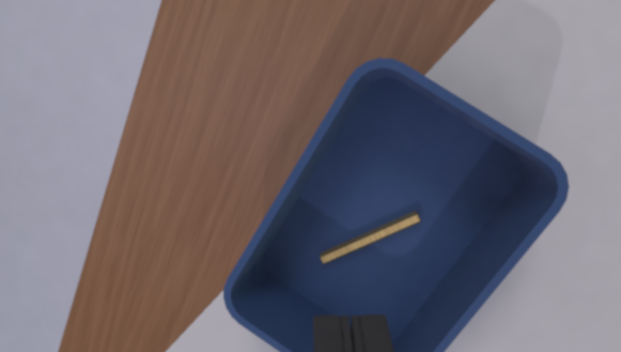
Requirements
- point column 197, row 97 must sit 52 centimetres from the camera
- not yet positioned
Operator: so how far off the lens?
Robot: 30.7 centimetres.
